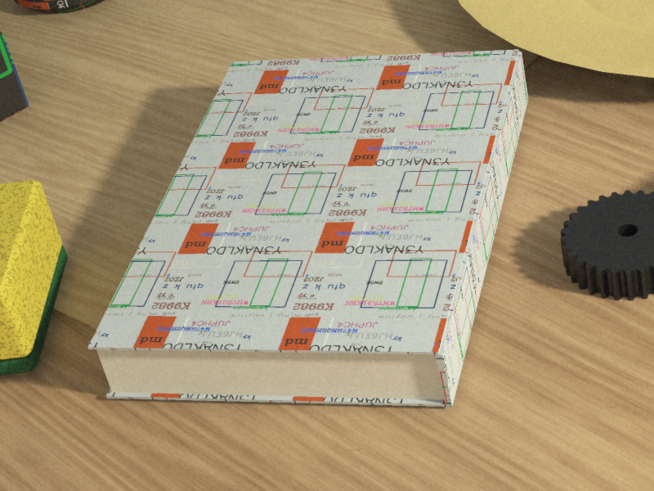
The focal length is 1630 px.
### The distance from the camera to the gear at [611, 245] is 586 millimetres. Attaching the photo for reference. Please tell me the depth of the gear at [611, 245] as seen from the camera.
586 millimetres

